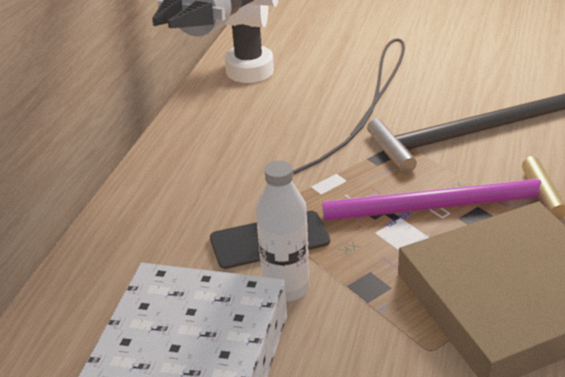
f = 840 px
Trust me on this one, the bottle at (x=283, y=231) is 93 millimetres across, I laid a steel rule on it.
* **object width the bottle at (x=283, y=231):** 93 millimetres
